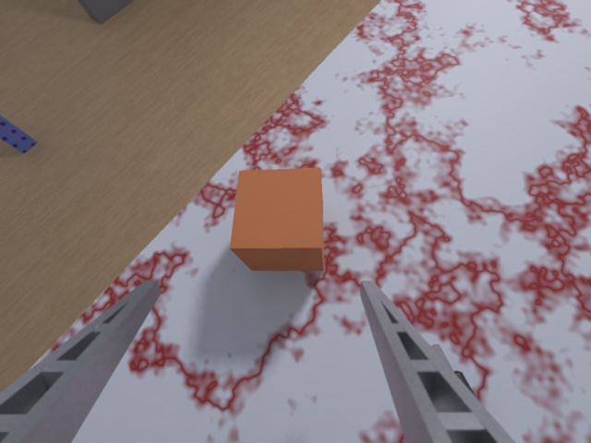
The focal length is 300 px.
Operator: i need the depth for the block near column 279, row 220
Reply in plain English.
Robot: Roughly 12.4 cm from the viewpoint.
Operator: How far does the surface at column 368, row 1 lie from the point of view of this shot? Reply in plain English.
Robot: Its depth is about 128.4 cm.
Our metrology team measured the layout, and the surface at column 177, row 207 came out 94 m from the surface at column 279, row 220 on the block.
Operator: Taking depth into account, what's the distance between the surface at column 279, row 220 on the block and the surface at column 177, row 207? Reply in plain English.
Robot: Roughly 93.5 cm. The 94 m figure must have the wrong number or unit.
